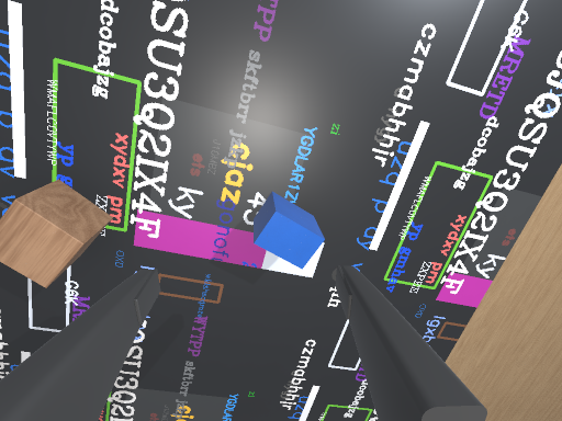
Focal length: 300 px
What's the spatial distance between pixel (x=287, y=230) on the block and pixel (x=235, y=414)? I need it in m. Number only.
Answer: 0.254
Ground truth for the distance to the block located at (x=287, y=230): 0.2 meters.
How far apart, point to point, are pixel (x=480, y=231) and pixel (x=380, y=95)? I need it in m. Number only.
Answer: 0.15
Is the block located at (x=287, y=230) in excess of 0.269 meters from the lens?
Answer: no
